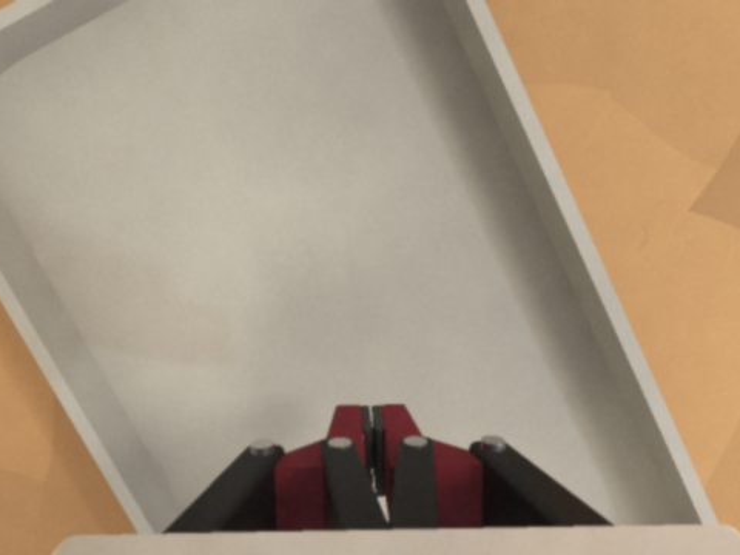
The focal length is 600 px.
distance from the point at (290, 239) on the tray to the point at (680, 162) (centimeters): 12
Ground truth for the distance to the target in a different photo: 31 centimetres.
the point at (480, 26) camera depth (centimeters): 16
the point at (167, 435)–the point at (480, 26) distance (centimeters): 15
